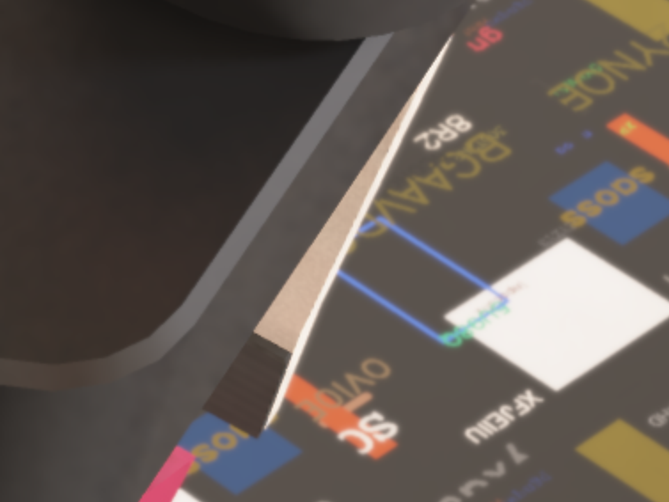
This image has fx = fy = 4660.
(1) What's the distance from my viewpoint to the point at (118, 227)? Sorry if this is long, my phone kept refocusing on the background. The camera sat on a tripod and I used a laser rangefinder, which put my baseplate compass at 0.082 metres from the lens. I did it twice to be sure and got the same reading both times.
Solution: 0.444 metres.
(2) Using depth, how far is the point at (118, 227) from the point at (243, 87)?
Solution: 0.023 metres.
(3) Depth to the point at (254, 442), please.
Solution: 2.24 metres.
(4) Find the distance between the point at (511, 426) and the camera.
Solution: 2.251 metres.
